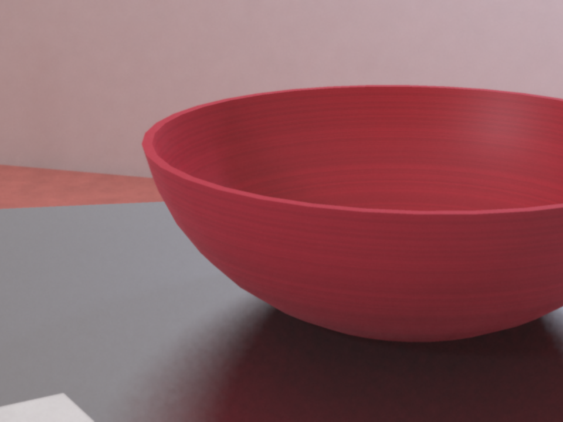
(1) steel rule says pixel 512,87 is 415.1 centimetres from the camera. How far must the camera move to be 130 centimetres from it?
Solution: 285.1 centimetres
